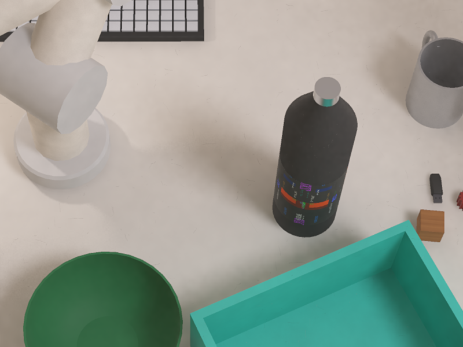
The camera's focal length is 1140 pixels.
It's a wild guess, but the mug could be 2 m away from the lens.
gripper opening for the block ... 0.04 m
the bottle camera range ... 1.35 m
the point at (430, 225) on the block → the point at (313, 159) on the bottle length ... 0.26 m
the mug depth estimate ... 1.65 m
